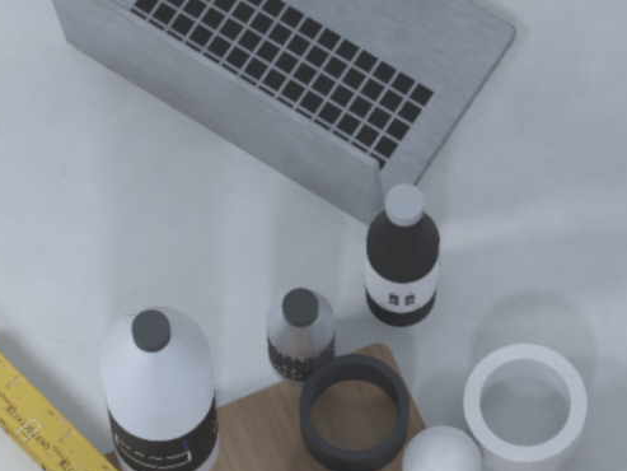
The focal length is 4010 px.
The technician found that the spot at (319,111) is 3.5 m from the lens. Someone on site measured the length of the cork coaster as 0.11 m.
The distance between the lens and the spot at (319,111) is 3.5 m.
